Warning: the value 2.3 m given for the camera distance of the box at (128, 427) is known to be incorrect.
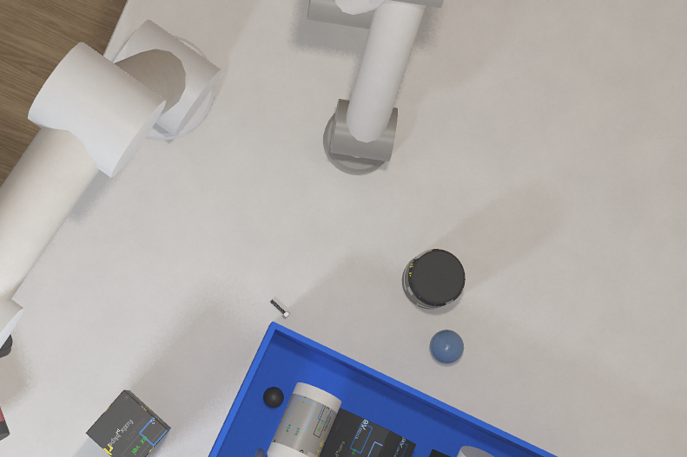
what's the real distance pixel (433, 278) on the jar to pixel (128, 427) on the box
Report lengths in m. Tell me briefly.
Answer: 0.42 m or so.
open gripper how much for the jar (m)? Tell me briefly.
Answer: Maybe 0.08 m.
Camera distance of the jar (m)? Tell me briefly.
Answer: Somewhere near 2.38 m.
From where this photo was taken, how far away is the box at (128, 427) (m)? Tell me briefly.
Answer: Close to 2.26 m.
